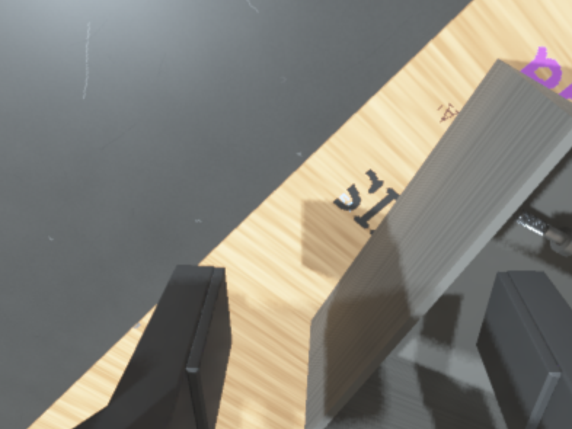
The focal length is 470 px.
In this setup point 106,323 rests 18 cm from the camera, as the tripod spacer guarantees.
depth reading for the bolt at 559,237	13 cm.
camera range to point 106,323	18 cm.
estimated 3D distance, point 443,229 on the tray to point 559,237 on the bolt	5 cm.
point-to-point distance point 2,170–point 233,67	8 cm.
